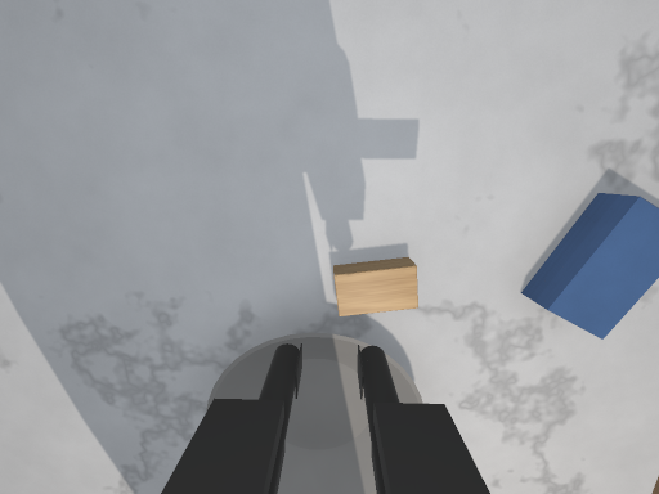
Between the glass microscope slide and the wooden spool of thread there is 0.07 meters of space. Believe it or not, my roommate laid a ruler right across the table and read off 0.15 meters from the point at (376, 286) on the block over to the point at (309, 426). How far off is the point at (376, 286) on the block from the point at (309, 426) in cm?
15 cm

